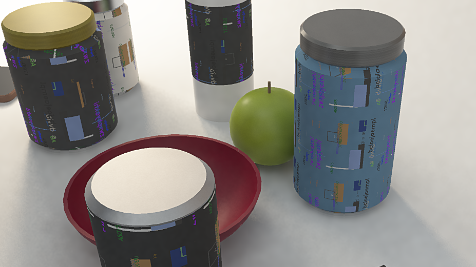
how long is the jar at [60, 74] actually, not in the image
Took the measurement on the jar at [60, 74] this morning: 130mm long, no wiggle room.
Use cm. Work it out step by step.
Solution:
Real size = 13.0 cm (given)
No estimate is needed, so the answer is 13.0 cm.
